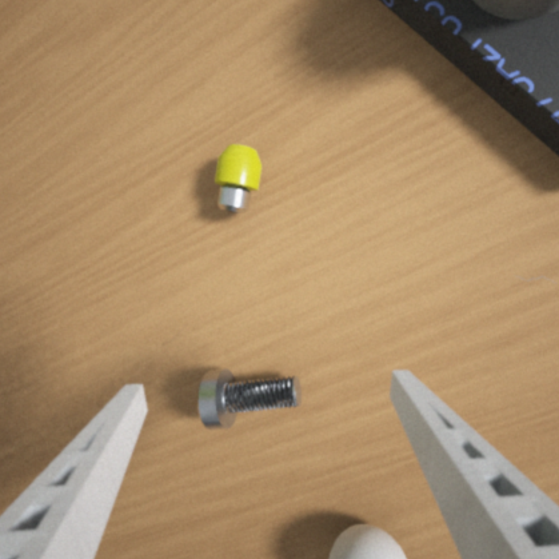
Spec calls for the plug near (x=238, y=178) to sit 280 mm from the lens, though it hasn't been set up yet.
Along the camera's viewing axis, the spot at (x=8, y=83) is 228 mm out.
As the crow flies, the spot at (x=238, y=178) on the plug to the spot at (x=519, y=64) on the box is 135 mm.
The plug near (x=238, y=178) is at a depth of 173 mm.
